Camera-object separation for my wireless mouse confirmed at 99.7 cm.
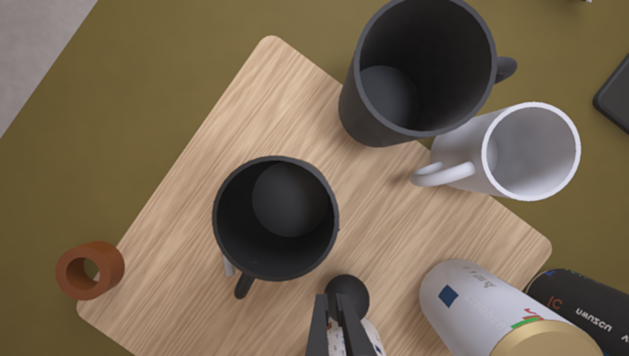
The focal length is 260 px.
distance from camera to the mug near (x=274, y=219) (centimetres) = 25.8
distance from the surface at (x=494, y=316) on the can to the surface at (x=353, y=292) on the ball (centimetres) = 10.1
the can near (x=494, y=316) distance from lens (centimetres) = 17.3
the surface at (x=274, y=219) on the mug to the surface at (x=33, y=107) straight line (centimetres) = 26
